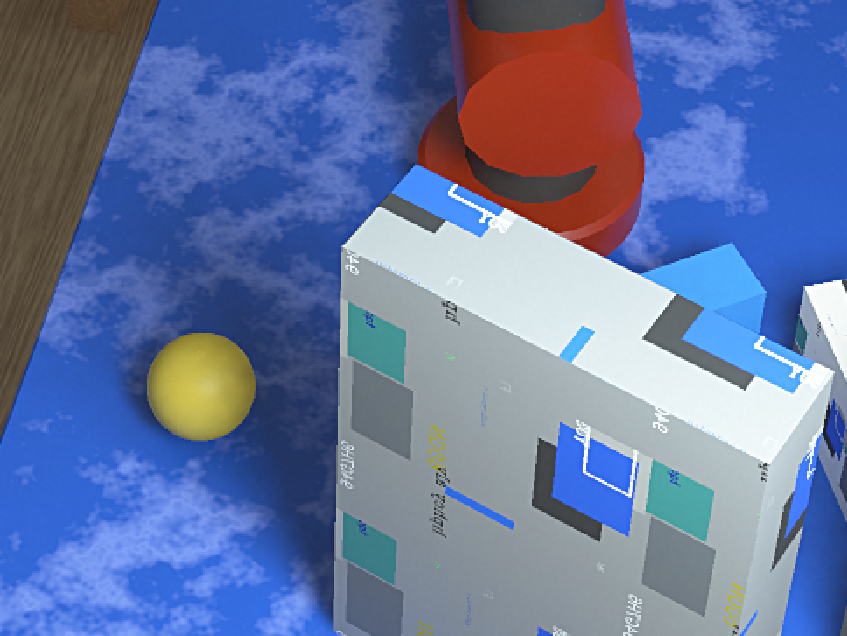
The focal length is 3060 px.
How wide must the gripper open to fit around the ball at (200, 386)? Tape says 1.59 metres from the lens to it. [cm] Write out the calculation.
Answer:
Distance ≈ 159.0 cm (your figure)
Edges: (147, 387), (254, 387)
Apparent span = 254 − 147 = 107 px
Real span = distance × apparent span ÷ focal length = 159.0 × 107 ÷ 3060 = 5.6 cm
